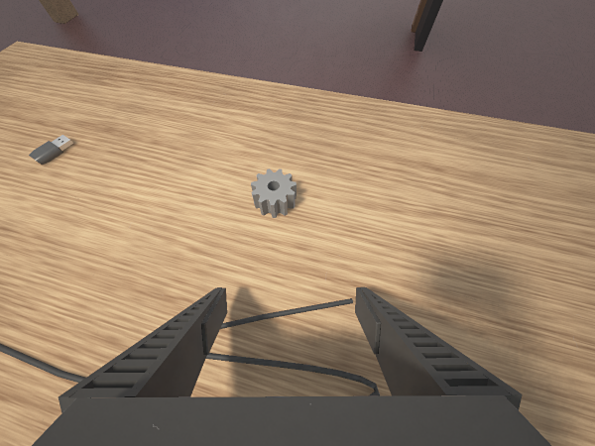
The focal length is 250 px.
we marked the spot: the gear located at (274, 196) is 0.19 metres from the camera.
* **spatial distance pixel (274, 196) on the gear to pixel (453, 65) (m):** 2.14
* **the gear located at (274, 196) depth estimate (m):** 0.19
